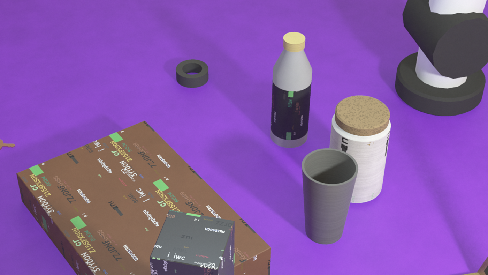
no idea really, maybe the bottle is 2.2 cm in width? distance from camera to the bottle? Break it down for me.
Actual size ≈ 5.4 cm
Edge pixels: (272, 88), (310, 91)
Size in pixels = √((310 - 272)² + (91 - 88)²) = 38 px
Focal length ≈ 910 px
Distance from the camera = focal length × actual size / size in pixels = 910 × 5.4 / 38 = 129.3 cm
